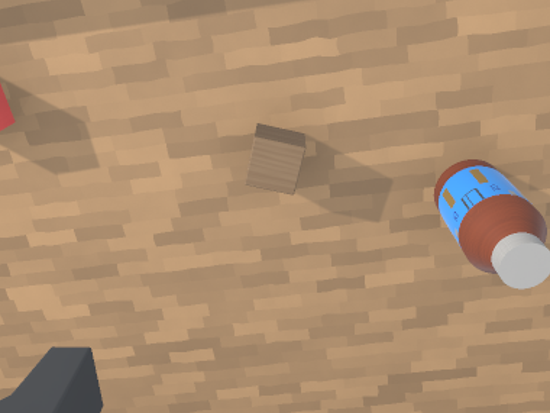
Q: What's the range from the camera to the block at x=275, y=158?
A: Roughly 0.367 metres
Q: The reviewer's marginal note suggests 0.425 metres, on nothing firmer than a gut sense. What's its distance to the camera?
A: Roughly 0.367 metres
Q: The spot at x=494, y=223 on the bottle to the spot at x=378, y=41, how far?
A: Roughly 0.142 metres
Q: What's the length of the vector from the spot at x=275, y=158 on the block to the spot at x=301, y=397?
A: Roughly 0.245 metres
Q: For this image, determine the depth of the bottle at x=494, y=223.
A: Roughly 0.325 metres
